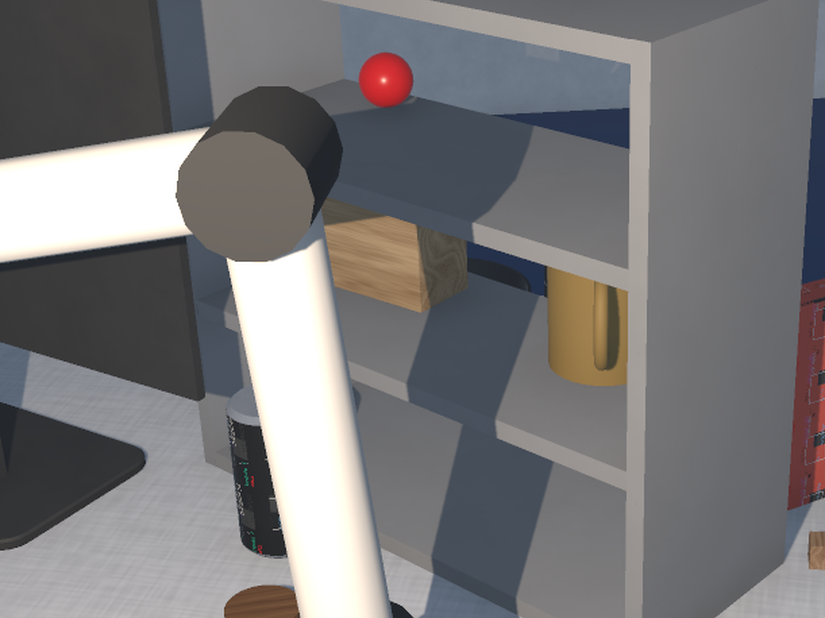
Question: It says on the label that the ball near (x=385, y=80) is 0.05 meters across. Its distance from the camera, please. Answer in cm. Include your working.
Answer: Real span ≈ 5.0 cm (given)
Edge pixels: (359, 80), (412, 80)
Span in pixels = 412 − 359 = 53 px
Focal length ≈ 1600 px
Distance = focal length × real span ÷ span in pixels = 1600 × 5.0 ÷ 53 = 150.9 cm
